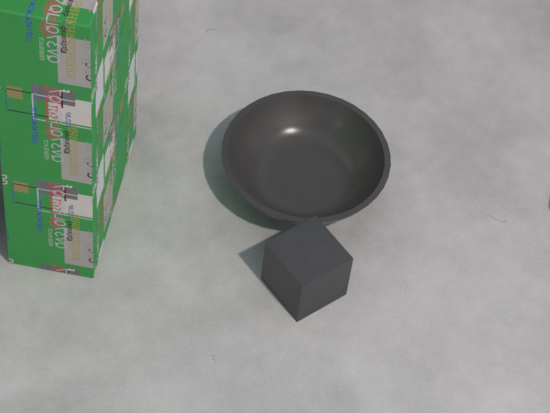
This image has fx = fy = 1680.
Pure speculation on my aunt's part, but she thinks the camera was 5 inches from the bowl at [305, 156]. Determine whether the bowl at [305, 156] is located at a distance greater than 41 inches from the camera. no
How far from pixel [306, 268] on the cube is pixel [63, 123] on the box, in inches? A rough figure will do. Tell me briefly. Somewhere around 5 inches.
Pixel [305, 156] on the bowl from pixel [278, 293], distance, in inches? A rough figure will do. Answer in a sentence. That's roughly 3 inches.
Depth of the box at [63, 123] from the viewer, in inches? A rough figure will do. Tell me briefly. Approximately 28 inches.
